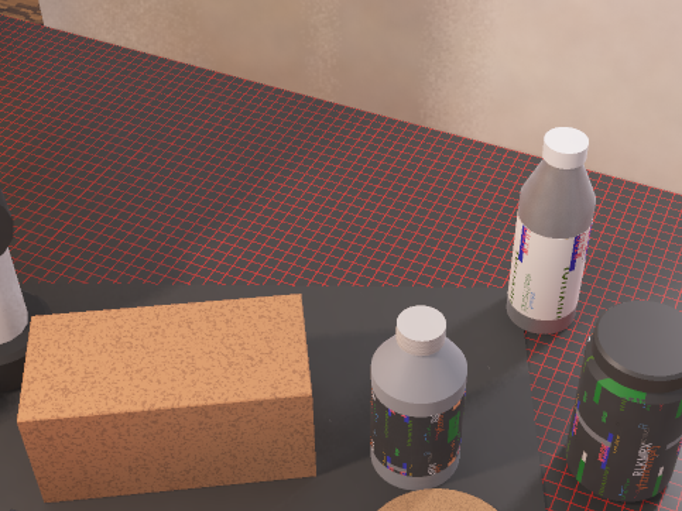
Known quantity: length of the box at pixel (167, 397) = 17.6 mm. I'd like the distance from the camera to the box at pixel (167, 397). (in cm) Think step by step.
17.6 mm can't be right, so I'll go by the picture.
Physical size ≈ 17.6 cm
Opposite edges: (19, 411), (309, 386)
Size in pixels = √((309 − 19)² + (411 − 386)²) = 291 px
Focal length ≈ 1110 px
Depth = focal length × physical size ÷ size in pixels = 1110 × 17.6 ÷ 291 = 67.1 cm
